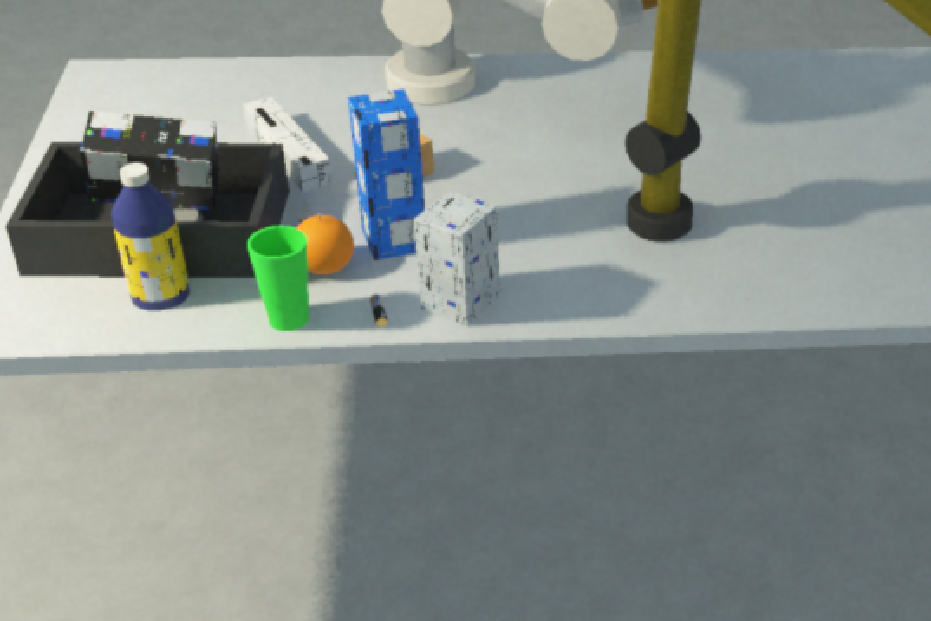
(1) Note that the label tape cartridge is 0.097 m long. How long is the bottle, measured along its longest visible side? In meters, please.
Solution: 0.18 m
